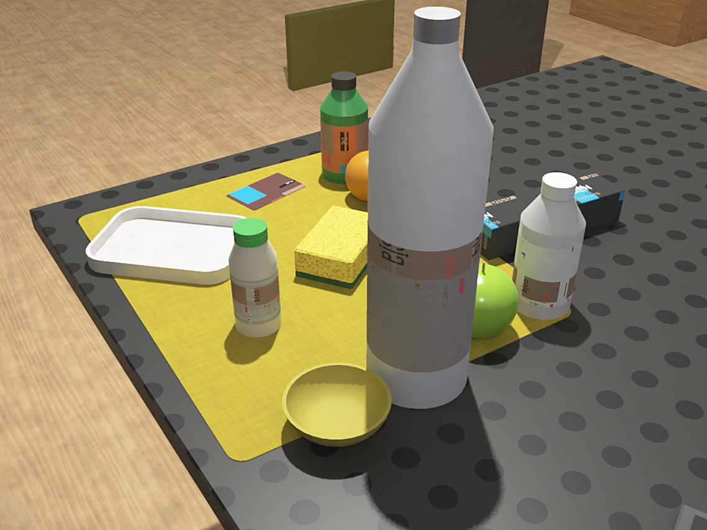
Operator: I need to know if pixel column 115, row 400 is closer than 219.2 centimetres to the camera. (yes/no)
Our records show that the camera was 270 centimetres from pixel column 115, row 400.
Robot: No.
